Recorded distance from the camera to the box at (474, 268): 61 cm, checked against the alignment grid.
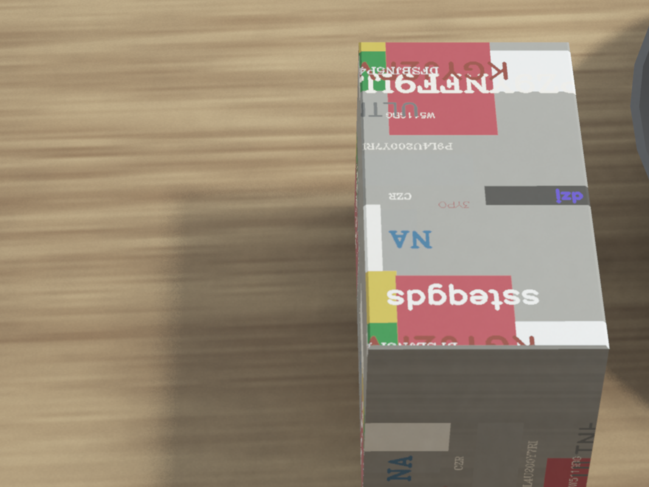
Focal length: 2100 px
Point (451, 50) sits 67.4 cm from the camera.
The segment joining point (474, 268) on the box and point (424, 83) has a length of 8 cm.
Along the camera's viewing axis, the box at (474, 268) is 61 cm out.
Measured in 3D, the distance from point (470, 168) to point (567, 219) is 3.5 cm.
